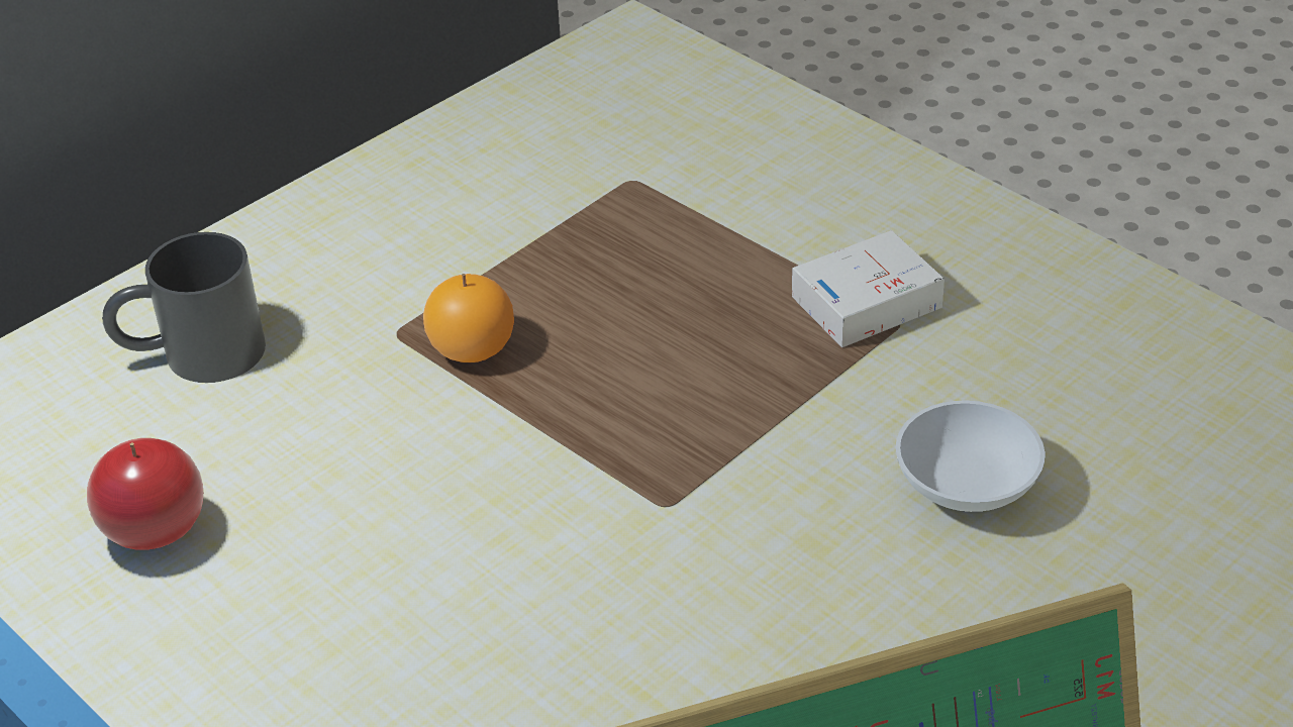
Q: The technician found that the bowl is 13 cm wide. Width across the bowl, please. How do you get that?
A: Actual span ≈ 13.0 cm (from the question)
So the width is 13.0 cm.
